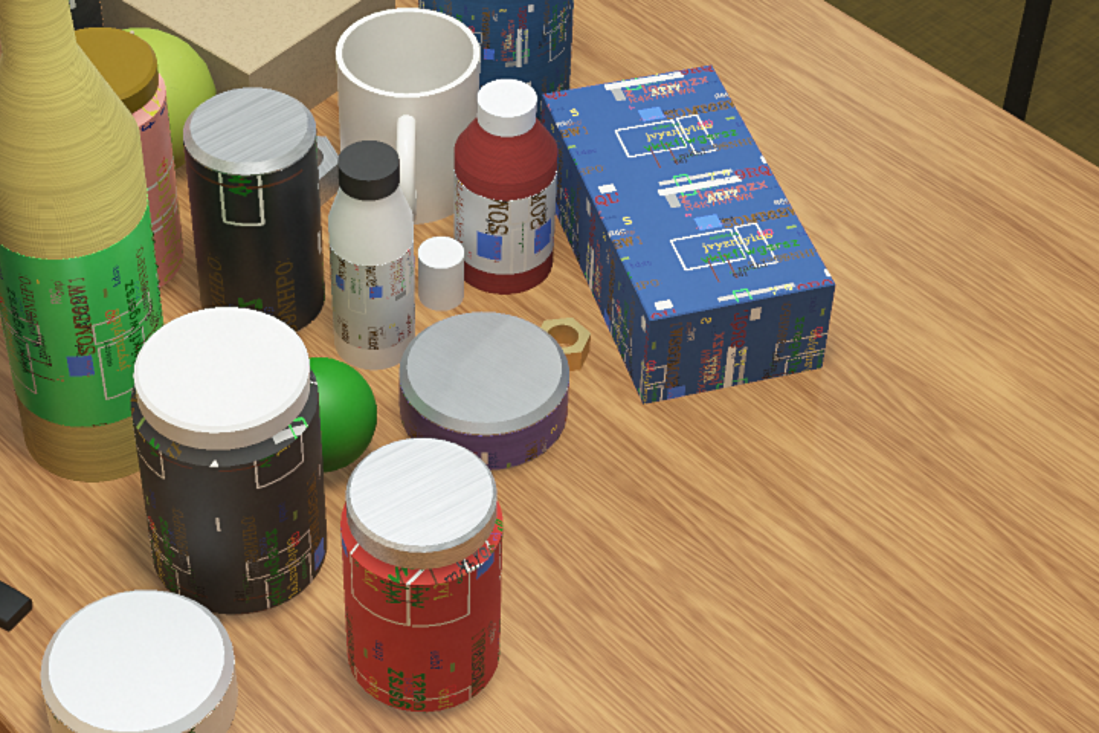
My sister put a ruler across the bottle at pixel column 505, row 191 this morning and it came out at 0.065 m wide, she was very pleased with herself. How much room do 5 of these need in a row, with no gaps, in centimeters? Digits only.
32.5
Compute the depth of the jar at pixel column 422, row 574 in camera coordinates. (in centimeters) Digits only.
119.2
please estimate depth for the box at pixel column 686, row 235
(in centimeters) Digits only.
144.4
